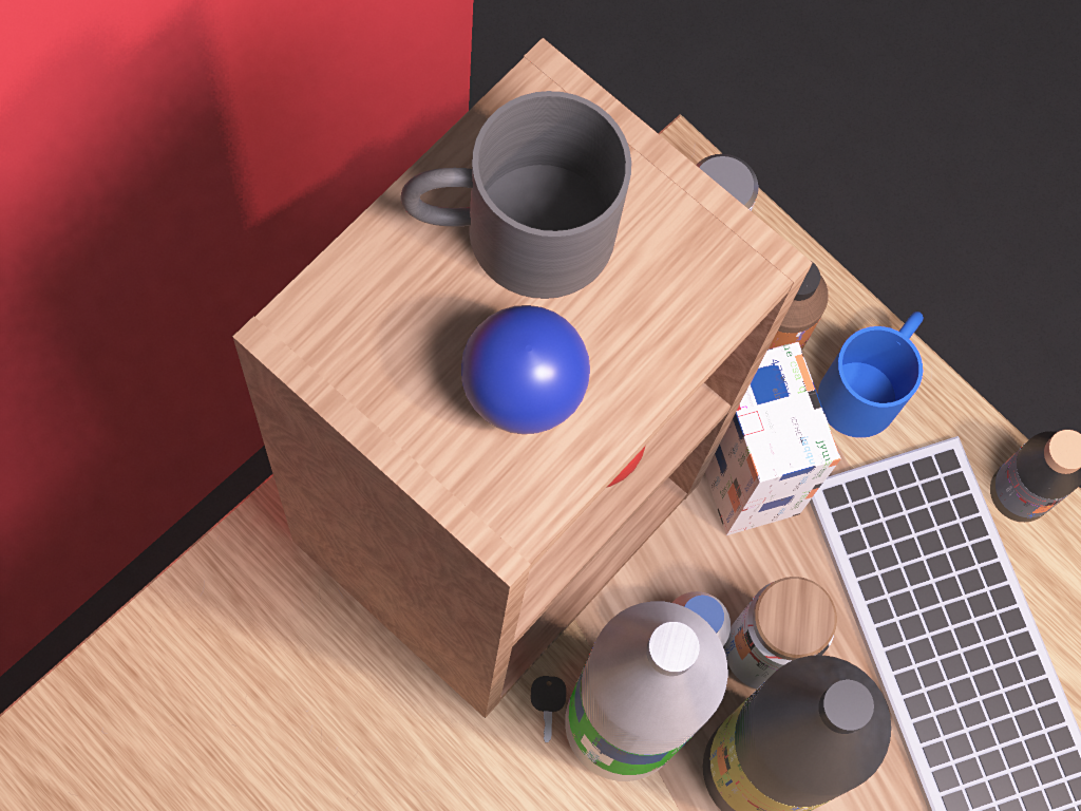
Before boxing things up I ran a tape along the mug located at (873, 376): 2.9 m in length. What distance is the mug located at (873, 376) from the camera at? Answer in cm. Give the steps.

2.9 m can't be right, so I'll go by the picture.
Actual size ≈ 11.0 cm
Endpoints: (839, 432), (914, 313)
Apparent size = √((914 − 839)² + (432 − 313)²) = 141 px
Focal length ≈ 1870 px
Depth = focal length × actual size / apparent size = 1870 × 11.0 / 141 = 145.9 cm
